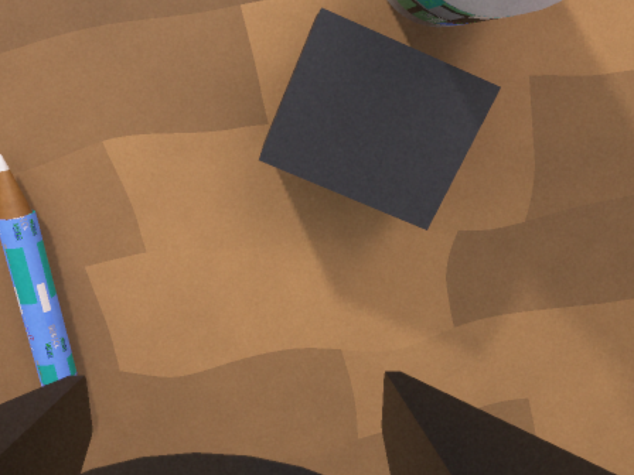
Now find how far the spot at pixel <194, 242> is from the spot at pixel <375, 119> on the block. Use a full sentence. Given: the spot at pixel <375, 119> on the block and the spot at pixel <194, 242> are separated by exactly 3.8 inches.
The segment joining the spot at pixel <375, 119> on the block and the spot at pixel <194, 242> has a length of 3.8 inches.
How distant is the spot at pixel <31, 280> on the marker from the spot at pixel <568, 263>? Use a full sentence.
The 3D distance between the spot at pixel <31, 280> on the marker and the spot at pixel <568, 263> comes to 8.7 inches.
